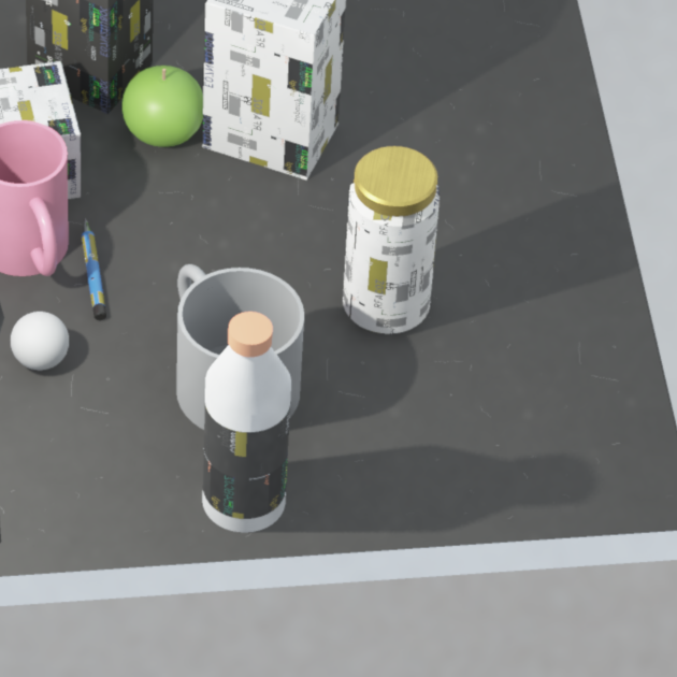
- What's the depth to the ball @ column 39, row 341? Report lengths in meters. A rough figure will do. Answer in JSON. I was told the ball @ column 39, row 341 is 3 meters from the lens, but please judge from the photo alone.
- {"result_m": 2.8}
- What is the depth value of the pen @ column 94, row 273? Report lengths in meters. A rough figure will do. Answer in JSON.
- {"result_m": 2.9}
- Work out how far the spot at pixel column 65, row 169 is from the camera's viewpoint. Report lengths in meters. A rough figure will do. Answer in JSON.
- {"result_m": 2.9}
